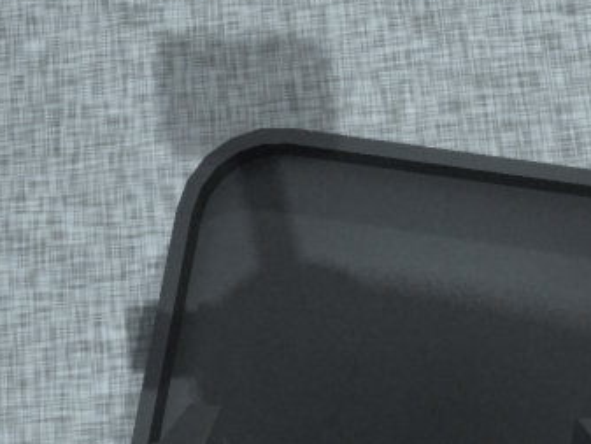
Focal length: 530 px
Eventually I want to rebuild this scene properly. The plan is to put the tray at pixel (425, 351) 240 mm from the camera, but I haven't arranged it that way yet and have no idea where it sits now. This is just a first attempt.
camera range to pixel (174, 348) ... 214 mm
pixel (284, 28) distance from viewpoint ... 250 mm
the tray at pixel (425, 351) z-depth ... 206 mm
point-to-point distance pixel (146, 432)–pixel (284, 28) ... 181 mm
